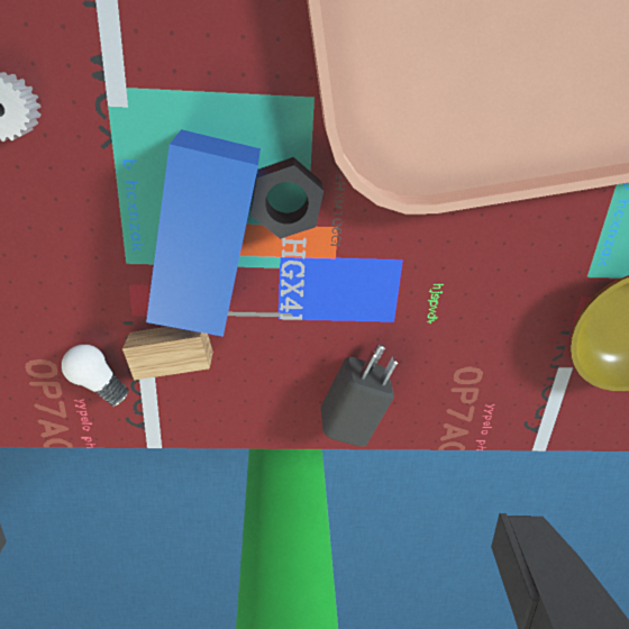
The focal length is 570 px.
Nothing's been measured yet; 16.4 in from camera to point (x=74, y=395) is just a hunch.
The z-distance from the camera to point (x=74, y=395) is 13.3 in.
